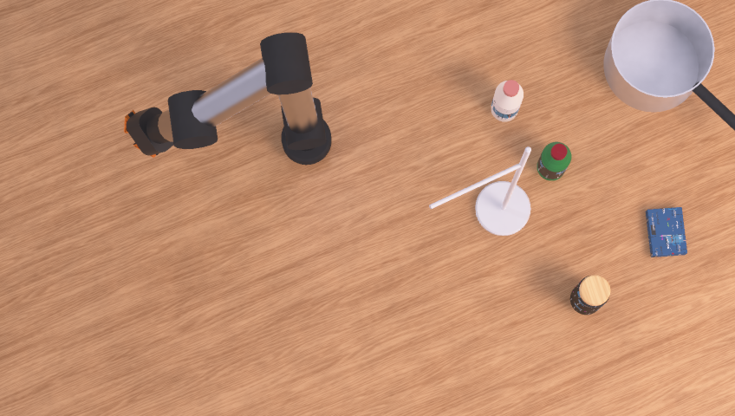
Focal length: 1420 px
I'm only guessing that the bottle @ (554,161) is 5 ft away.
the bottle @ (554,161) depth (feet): 9
